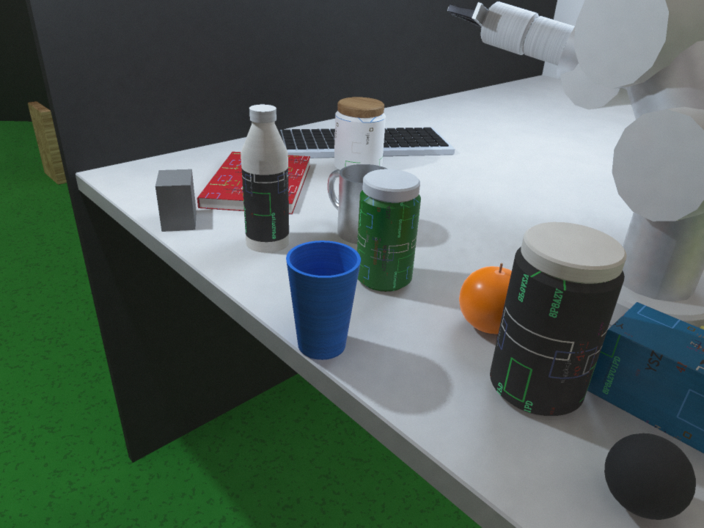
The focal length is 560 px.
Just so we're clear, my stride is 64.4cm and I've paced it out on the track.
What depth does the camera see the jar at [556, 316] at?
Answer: About 42.6cm from the camera.
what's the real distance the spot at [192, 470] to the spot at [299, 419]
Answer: It comes to 27cm.
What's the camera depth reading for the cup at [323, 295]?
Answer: The camera is 48.7cm from the cup at [323, 295].
